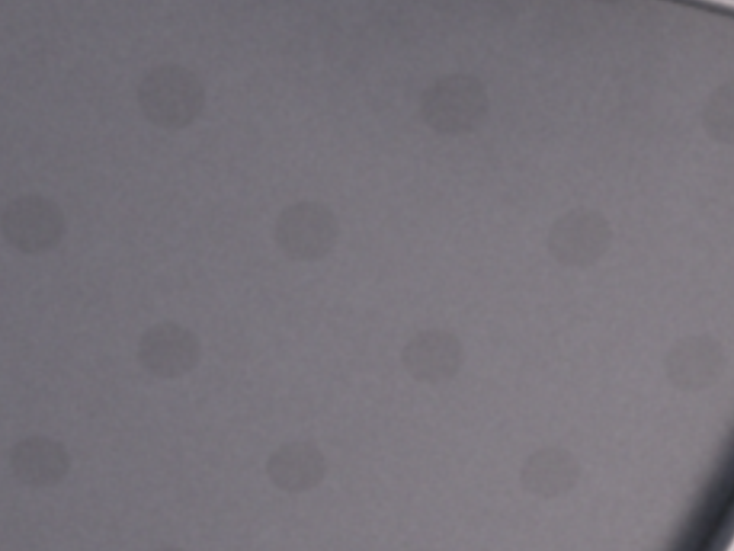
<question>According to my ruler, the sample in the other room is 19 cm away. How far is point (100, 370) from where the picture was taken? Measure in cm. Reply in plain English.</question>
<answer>Around 21 cm.</answer>
